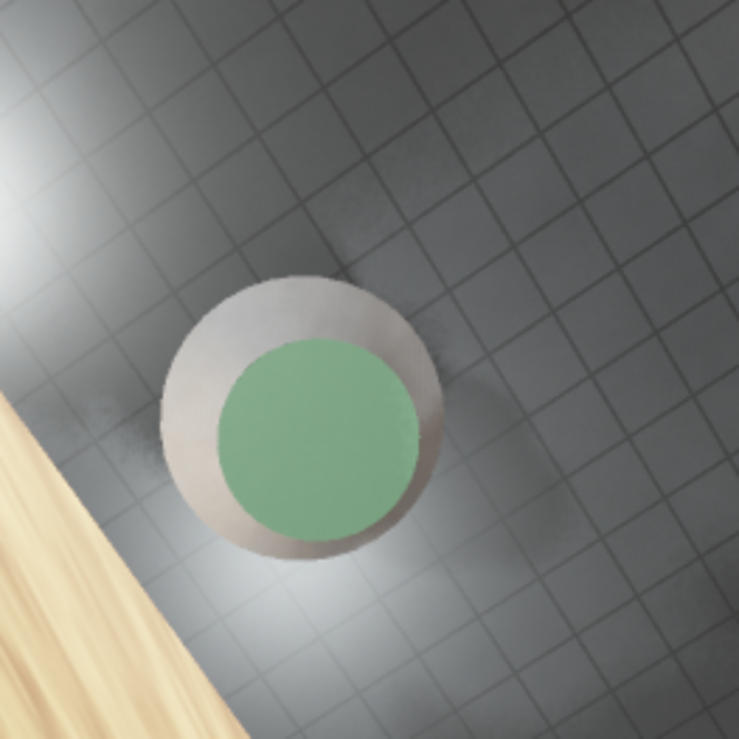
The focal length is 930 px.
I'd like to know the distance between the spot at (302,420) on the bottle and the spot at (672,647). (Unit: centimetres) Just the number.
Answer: 19.6
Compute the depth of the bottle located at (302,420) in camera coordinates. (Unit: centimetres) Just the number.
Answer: 13.8
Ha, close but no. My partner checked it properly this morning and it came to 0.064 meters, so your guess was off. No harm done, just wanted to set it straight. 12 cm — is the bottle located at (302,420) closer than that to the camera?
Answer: Yes
